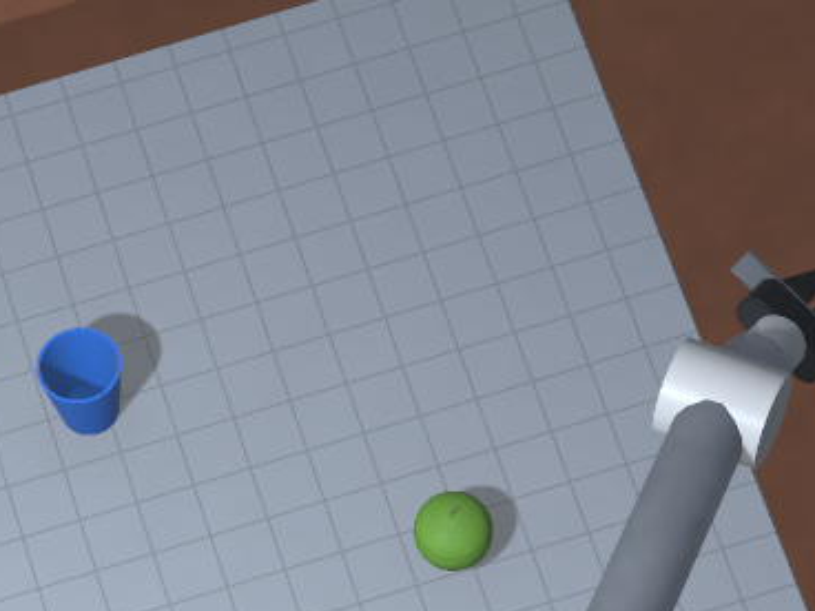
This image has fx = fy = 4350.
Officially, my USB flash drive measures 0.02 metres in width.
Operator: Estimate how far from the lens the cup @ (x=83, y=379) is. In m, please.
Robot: 3.63
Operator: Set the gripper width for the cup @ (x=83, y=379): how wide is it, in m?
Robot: 0.07
